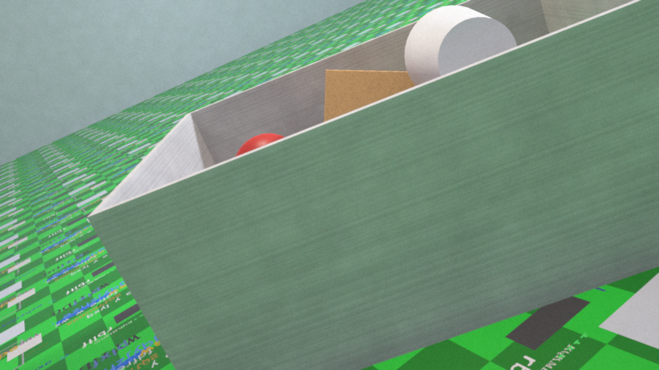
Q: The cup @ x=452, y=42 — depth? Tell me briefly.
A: The camera is 38.9 centimeters from the cup @ x=452, y=42.
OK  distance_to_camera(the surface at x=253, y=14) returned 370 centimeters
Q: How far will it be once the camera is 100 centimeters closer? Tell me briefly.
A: It works out to 270 centimeters.
